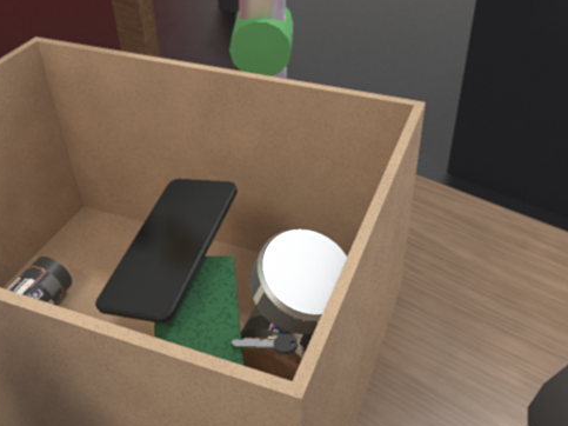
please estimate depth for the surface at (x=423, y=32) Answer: 281.9 centimeters
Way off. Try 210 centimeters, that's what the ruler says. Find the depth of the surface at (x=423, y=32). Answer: 210 centimeters
